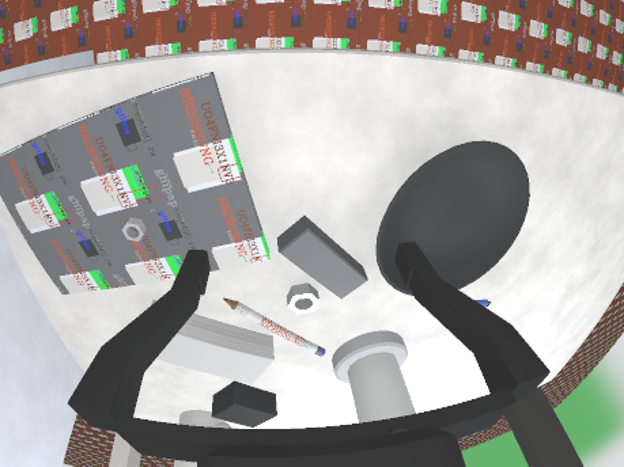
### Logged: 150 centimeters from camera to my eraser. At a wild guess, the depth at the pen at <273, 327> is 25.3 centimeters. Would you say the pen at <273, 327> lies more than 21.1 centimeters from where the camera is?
Yes

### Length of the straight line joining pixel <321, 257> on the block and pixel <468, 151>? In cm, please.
About 14.1 centimeters.

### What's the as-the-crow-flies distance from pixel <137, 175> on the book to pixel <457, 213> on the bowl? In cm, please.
roughly 26.6 centimeters

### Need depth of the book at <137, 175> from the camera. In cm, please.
It's about 21 centimeters away.

